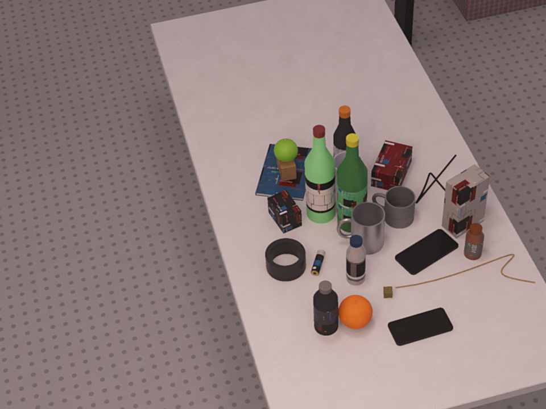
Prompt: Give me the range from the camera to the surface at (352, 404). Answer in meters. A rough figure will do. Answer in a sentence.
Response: The surface at (352, 404) has a depth from the camera of 2.4m.

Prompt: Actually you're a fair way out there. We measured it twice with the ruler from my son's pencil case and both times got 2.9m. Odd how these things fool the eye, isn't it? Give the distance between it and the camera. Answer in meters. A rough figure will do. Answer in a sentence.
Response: The camera is separated from the surface at (352, 404) by 2.9m.

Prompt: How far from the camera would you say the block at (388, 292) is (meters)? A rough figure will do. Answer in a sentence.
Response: The scene depth at the block at (388, 292) is 3.1m.

